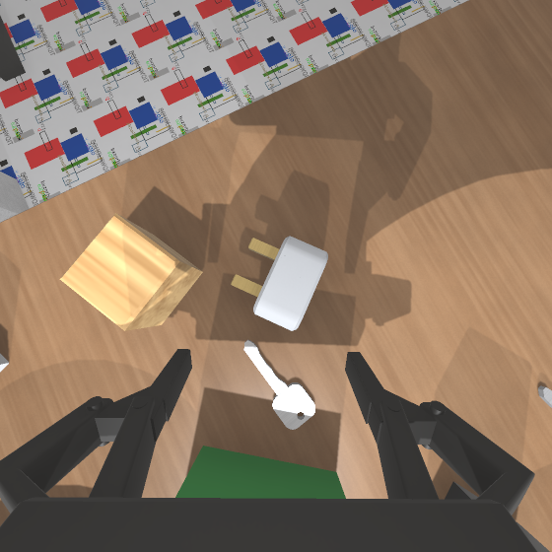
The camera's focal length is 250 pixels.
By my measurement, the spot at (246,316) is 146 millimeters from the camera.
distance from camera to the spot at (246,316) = 146 millimeters
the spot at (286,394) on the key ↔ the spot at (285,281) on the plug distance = 63 millimeters
